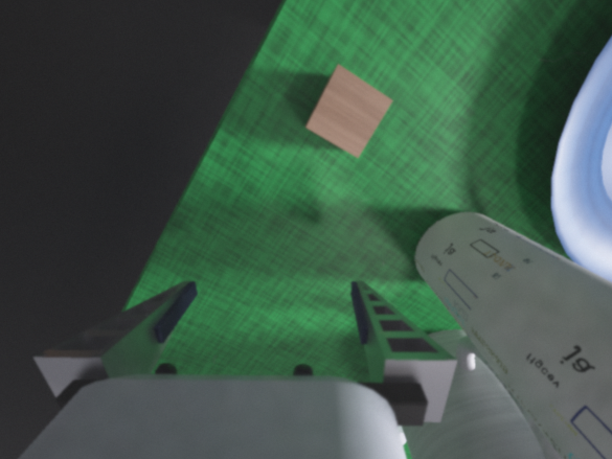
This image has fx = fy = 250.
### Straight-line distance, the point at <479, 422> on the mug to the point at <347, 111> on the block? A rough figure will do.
7 inches

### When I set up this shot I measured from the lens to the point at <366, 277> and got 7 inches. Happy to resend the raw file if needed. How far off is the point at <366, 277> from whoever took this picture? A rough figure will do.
7 inches

